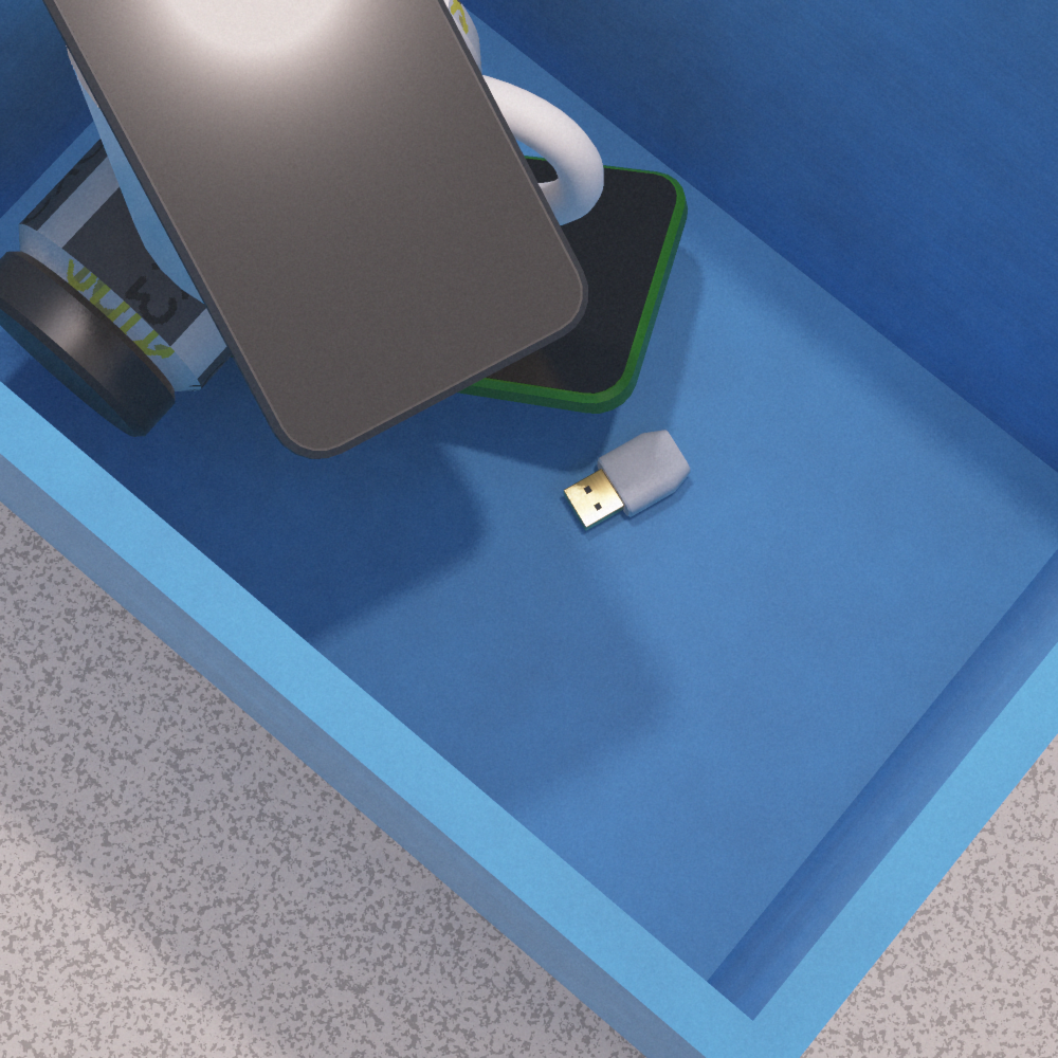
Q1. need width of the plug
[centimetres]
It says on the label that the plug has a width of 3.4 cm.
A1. 3.4 cm

